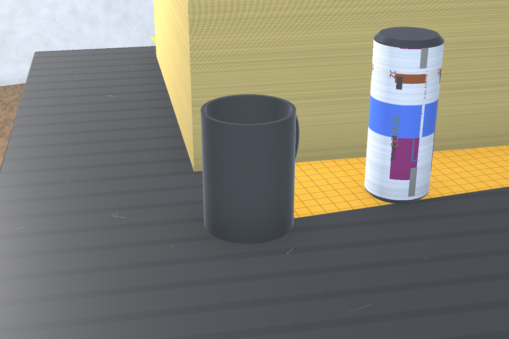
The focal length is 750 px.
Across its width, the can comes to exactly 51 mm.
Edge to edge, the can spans 51 mm.
